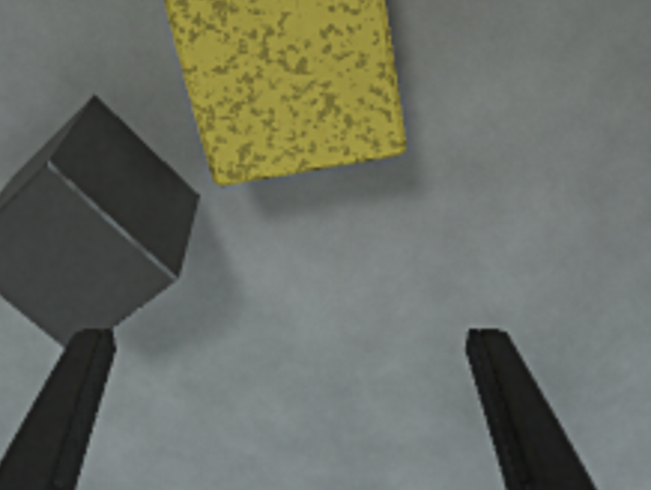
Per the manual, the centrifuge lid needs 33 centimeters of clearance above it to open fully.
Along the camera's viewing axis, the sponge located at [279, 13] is 18 centimeters out.
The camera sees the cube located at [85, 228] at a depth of 20 centimeters.
